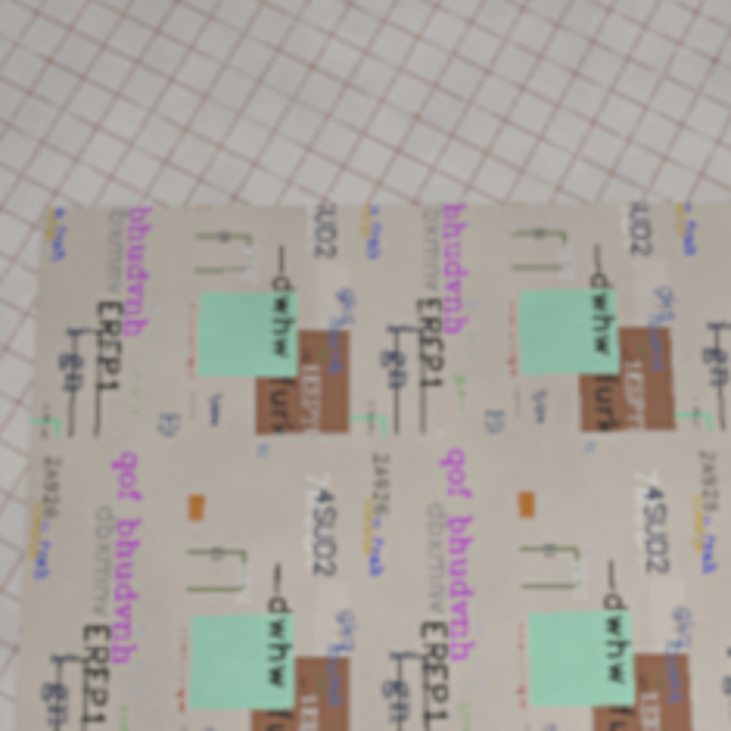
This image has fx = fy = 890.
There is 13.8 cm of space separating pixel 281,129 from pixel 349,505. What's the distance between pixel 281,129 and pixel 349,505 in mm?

138 millimeters

